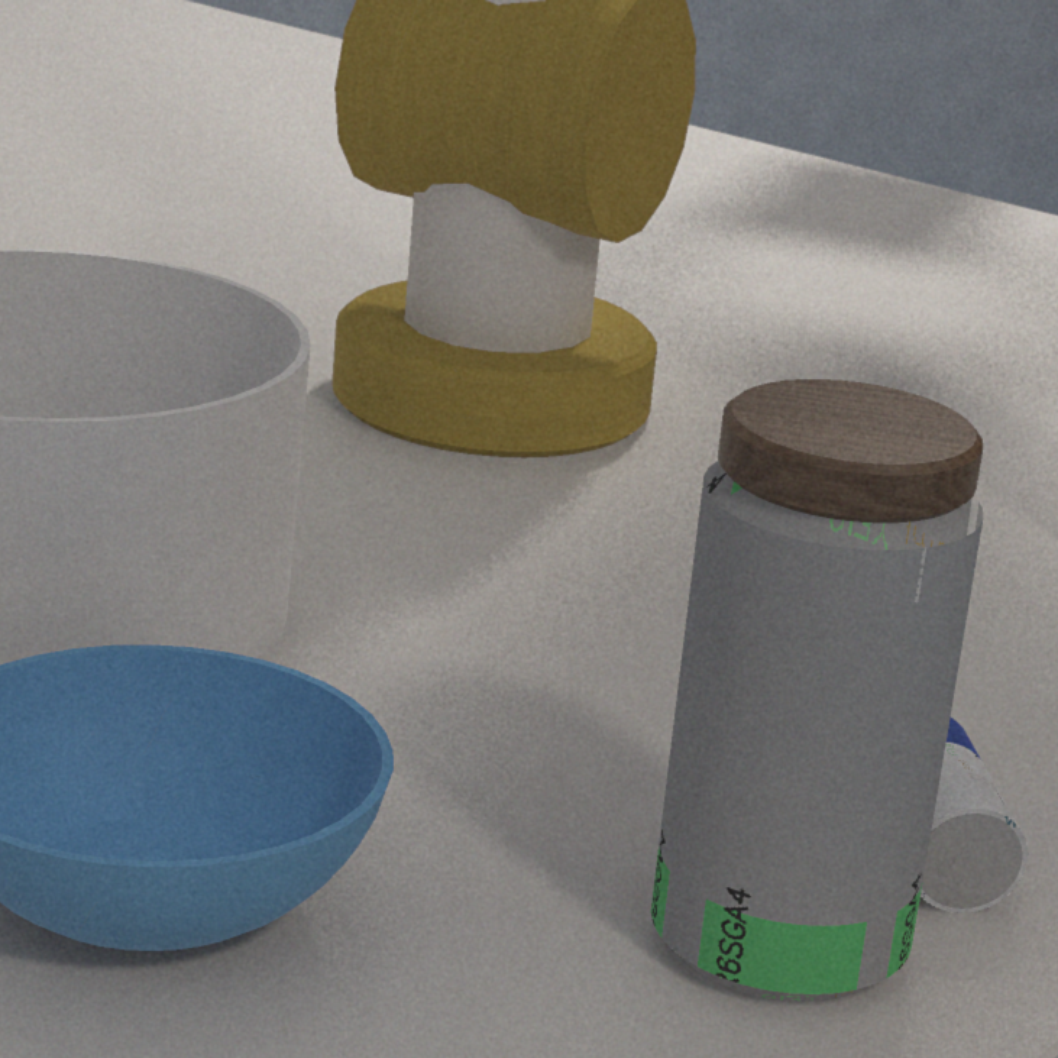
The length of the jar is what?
about 15.8 centimeters
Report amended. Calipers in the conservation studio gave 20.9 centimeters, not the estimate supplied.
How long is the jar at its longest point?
20.9 centimeters
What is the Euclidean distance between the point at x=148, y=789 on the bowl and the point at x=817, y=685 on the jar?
about 26.7 centimeters
